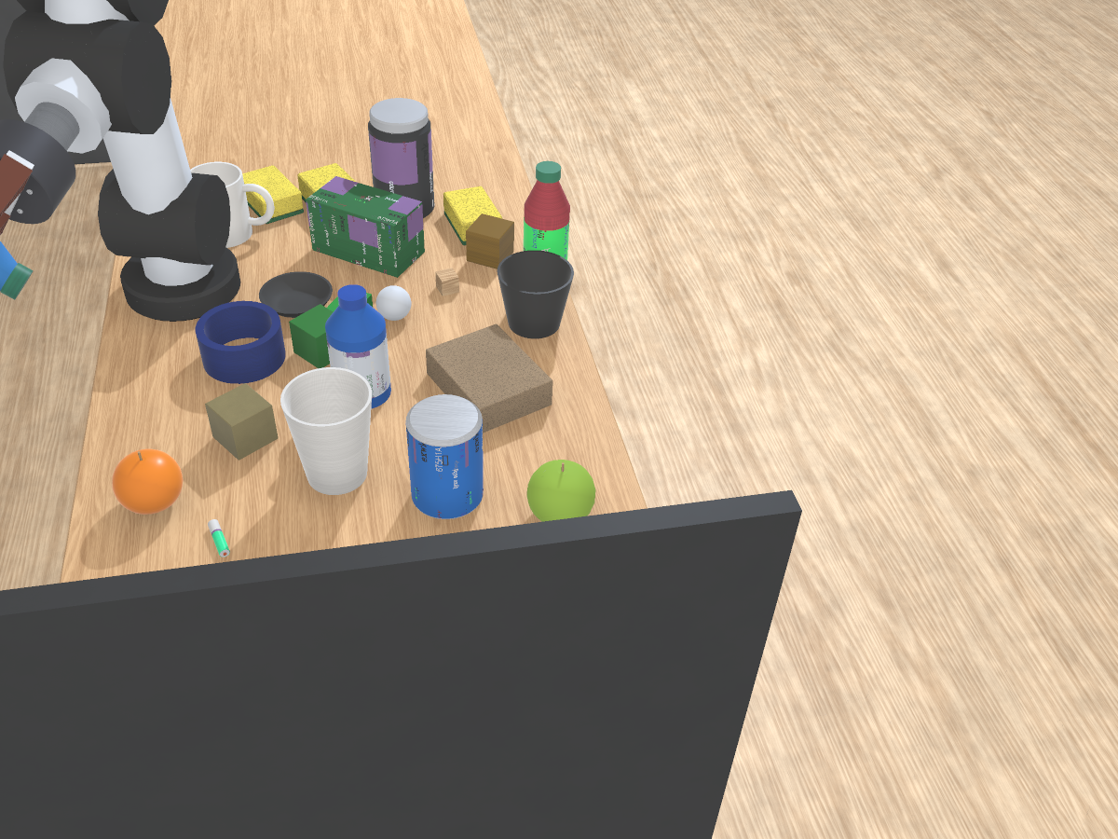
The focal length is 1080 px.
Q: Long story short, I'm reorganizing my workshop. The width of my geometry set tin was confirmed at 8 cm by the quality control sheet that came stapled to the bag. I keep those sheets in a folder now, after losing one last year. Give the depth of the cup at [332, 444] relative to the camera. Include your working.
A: Actual size ≈ 12.8 cm
Opposite edges: (326, 367), (326, 493)
Size in pixels = 493 - 367 = 126 px
Depth = focal length × actual size / size in pixels = 1080 × 12.8 / 126 = 109.7 cm
